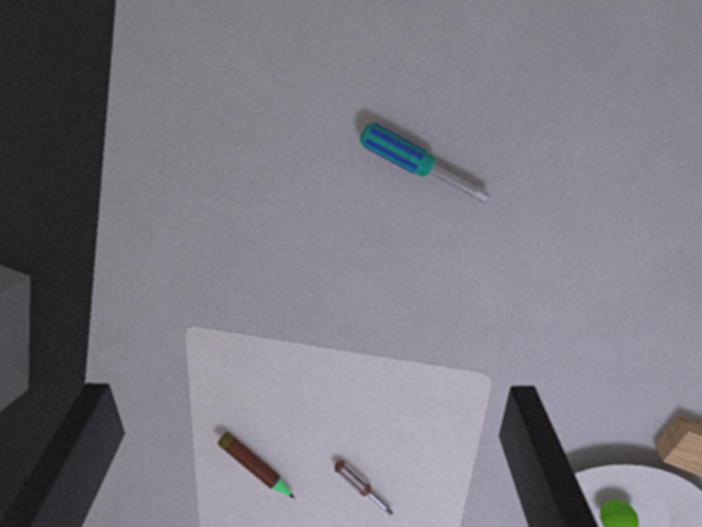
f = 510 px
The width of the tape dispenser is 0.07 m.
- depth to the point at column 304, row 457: 0.53 m
